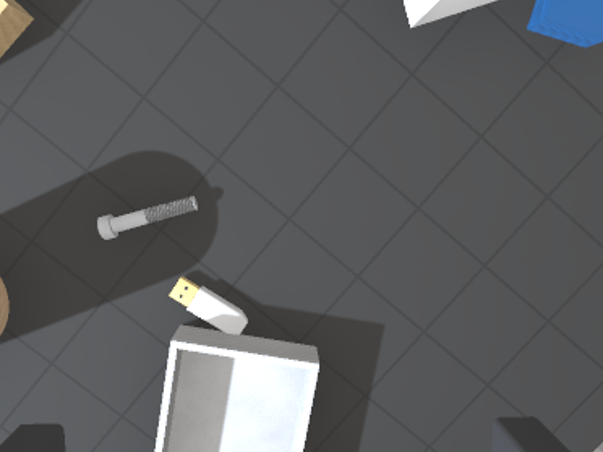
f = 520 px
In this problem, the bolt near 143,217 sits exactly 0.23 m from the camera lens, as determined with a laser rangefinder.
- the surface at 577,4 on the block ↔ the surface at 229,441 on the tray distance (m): 0.25
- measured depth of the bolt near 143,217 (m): 0.23
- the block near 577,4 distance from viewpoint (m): 0.22
